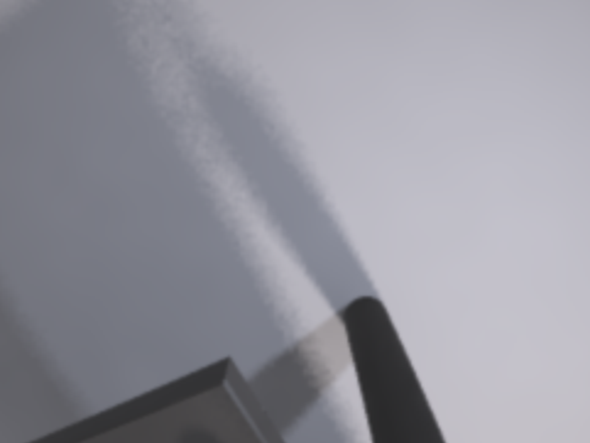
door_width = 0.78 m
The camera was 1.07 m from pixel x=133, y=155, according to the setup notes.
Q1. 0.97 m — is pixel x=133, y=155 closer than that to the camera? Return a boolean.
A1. false

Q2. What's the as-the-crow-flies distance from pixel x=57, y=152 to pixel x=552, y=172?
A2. I get 1.23 m.

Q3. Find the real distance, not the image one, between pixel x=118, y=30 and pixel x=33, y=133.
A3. Straight line: 0.33 m.

